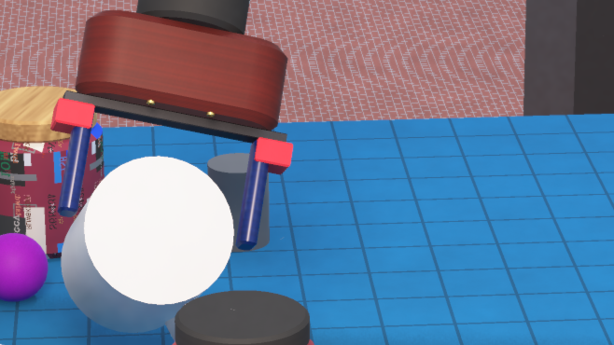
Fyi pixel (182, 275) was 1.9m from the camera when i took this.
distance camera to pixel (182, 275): 1.9m
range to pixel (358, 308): 2.2m
